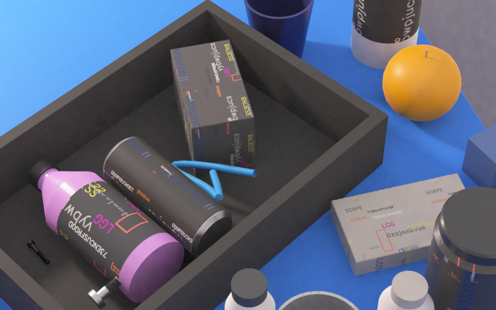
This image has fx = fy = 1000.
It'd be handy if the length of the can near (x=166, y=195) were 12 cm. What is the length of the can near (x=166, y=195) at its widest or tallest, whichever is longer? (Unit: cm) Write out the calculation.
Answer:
Distance ≈ 95.4 cm
Edge pixels: (113, 147), (218, 239)
Size in the image = sqrt((218 - 113)^2 + (239 - 147)^2) = 140 px
Physical size = distance * size in the image / focal length = 95.4 * 140 / 1000 = 13.4 cm
